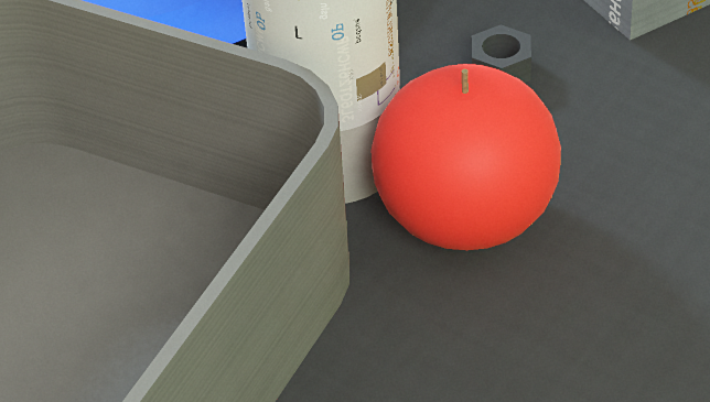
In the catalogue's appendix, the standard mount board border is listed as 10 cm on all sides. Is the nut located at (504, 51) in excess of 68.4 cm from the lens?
yes
